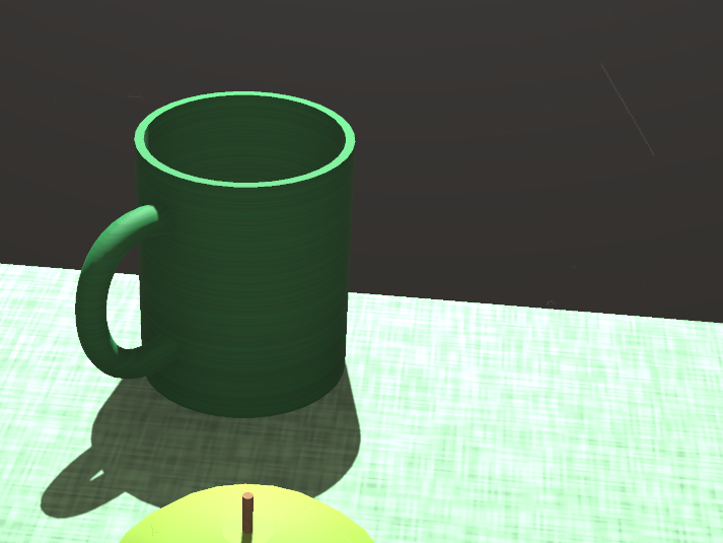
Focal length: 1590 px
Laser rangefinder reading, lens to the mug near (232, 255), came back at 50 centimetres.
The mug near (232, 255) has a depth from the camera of 50 centimetres.
